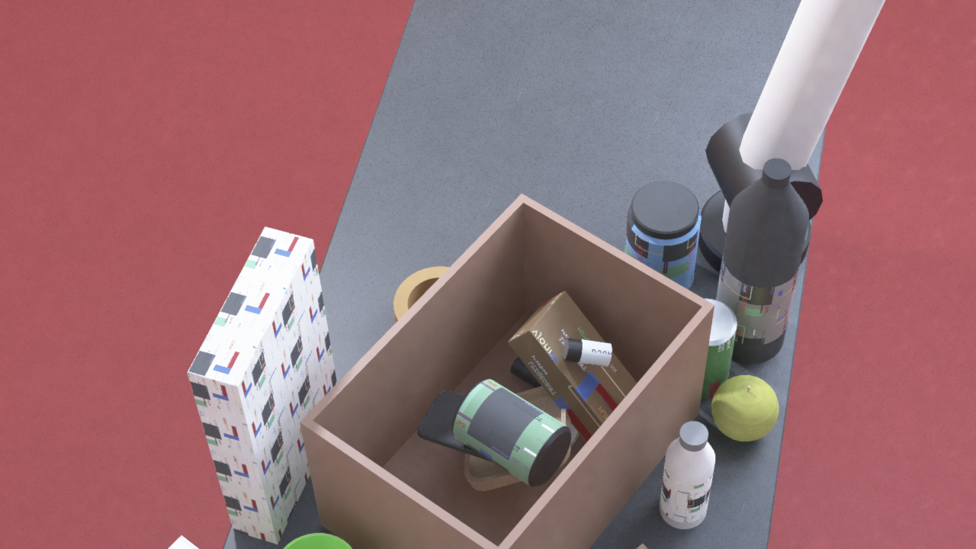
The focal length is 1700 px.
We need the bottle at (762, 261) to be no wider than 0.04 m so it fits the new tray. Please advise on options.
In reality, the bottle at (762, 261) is 0.09 m wide.
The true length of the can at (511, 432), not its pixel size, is 0.12 m.
